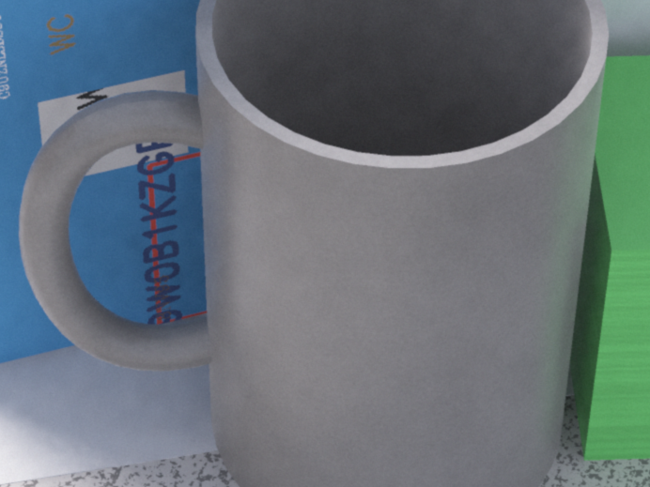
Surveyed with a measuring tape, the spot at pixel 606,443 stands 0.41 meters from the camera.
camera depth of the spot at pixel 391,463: 0.38 meters
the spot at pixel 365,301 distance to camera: 0.36 meters
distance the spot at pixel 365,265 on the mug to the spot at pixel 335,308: 0.01 meters
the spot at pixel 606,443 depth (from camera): 0.41 meters
